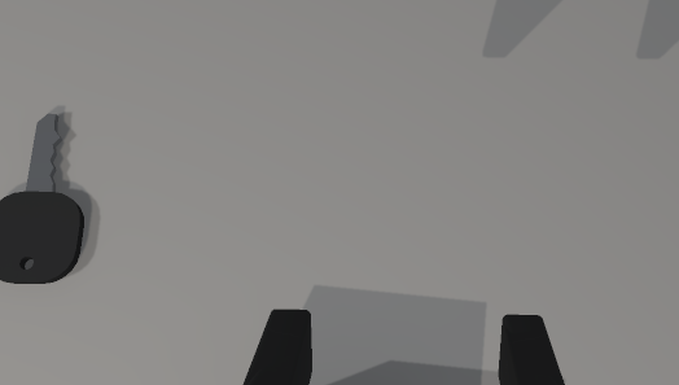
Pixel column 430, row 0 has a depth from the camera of 25 cm.
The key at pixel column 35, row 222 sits 23 cm from the camera.
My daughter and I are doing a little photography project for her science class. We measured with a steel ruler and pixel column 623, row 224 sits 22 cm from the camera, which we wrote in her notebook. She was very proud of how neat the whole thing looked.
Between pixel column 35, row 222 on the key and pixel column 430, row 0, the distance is 15 cm.
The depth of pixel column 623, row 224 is 22 cm.
